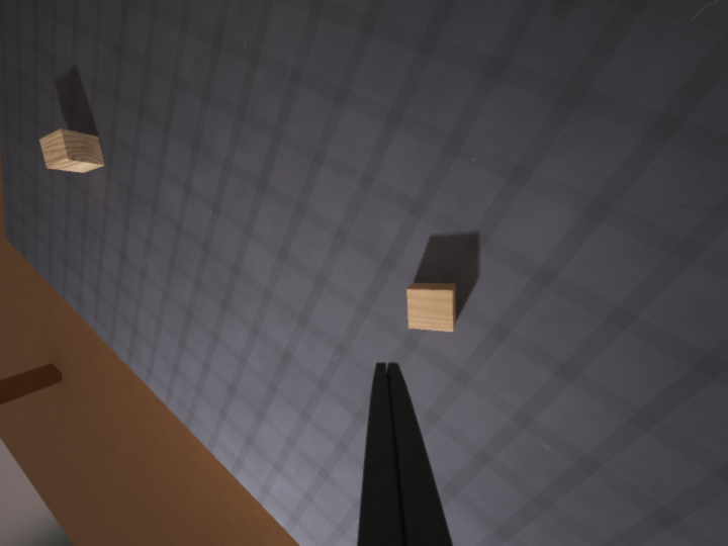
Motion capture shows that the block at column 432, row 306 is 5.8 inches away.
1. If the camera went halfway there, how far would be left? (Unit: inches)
2.9 inches
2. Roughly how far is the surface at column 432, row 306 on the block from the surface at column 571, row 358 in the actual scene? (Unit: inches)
3 inches
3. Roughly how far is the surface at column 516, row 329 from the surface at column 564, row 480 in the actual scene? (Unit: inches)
3.6 inches
